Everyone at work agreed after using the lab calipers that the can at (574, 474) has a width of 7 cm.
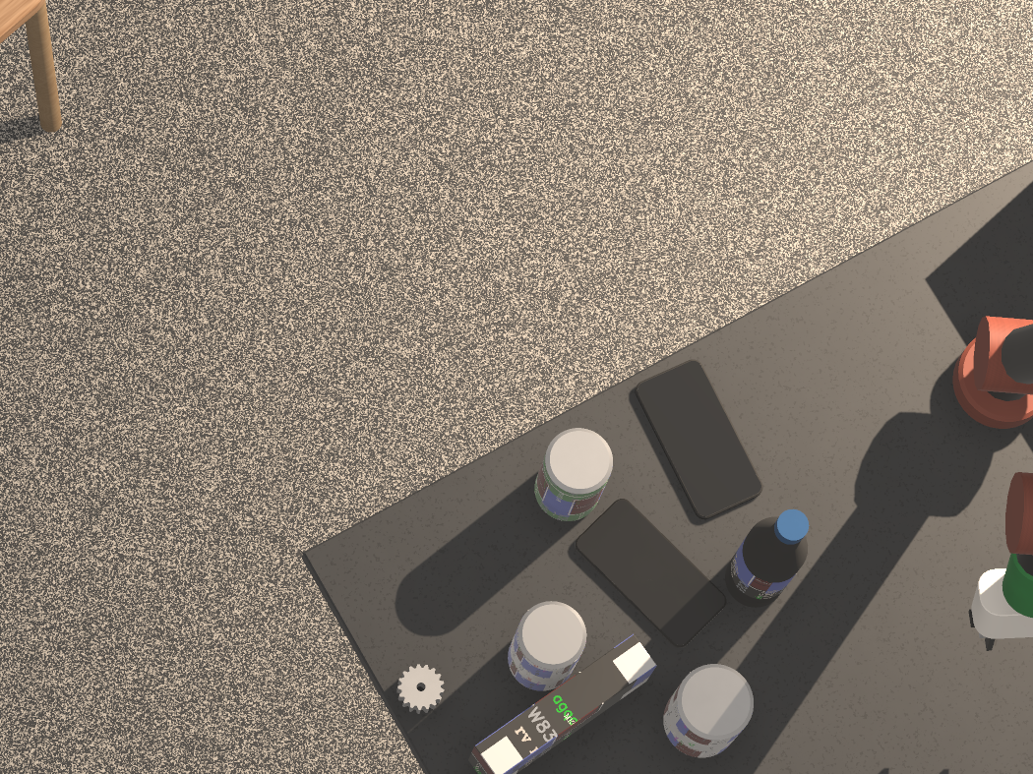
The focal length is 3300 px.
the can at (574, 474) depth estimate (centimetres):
351
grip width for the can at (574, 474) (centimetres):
7
